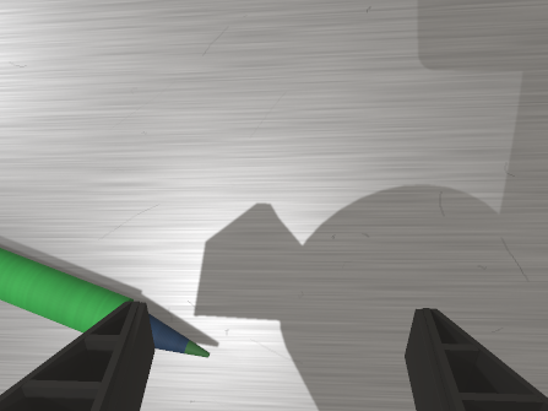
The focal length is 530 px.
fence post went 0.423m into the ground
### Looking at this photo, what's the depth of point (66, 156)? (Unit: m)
0.219m

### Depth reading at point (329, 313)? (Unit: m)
0.21m

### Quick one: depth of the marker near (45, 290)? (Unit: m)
0.202m

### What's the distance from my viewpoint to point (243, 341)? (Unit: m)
0.213m

